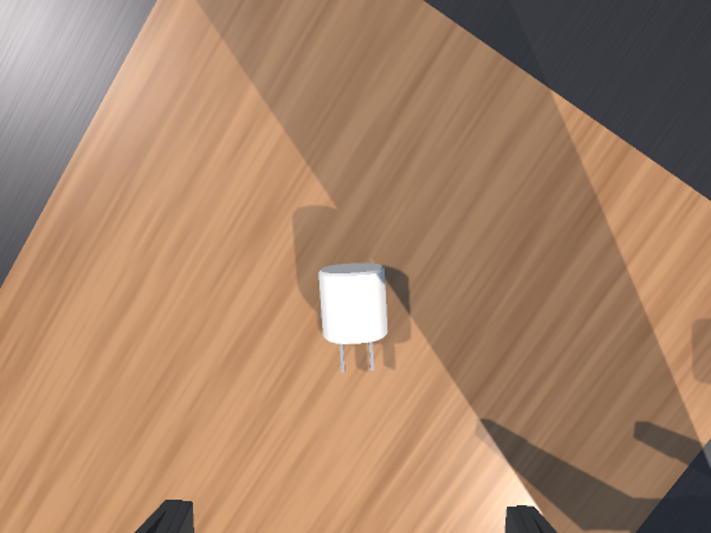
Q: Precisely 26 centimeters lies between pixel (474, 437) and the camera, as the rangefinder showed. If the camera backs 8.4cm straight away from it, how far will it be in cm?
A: 34.4
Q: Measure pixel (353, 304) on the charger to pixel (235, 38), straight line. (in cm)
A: 12.1
